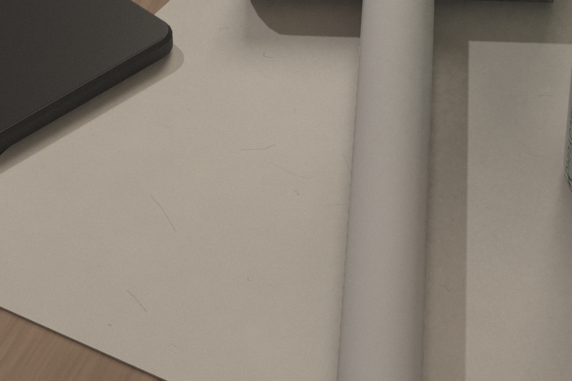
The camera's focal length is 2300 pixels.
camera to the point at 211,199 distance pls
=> 745 millimeters.
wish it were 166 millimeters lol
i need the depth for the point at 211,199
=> 745 millimeters.
